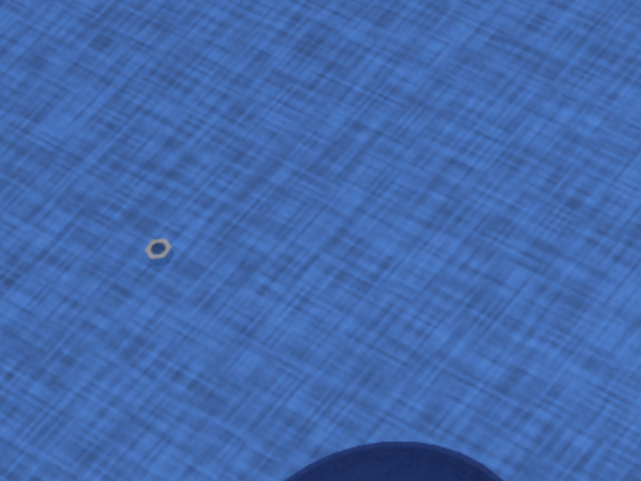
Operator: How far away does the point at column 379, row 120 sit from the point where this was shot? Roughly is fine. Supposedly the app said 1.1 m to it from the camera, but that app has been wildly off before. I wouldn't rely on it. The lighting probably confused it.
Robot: around 1.5 m
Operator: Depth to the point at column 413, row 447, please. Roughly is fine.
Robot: around 1.3 m
